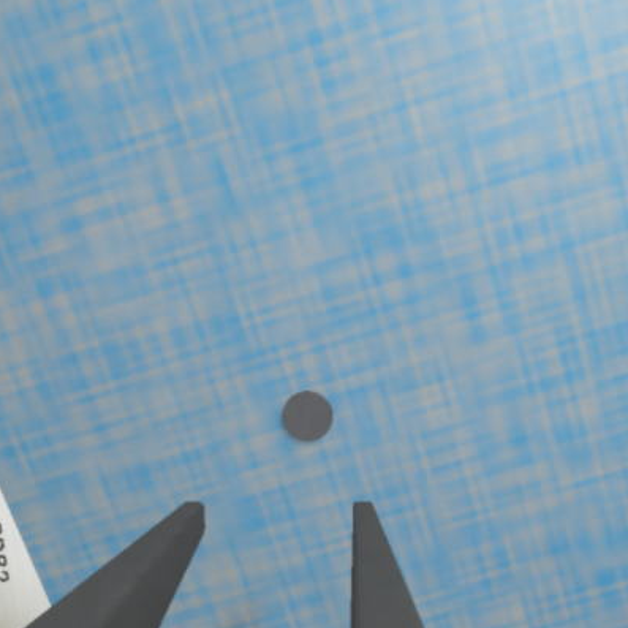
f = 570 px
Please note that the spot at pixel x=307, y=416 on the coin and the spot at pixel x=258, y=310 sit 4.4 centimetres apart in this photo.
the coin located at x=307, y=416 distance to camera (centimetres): 21.7
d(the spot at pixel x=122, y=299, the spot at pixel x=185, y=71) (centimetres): 8.4
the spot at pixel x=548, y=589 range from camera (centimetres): 21.9
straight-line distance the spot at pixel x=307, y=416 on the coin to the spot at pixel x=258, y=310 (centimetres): 4.4
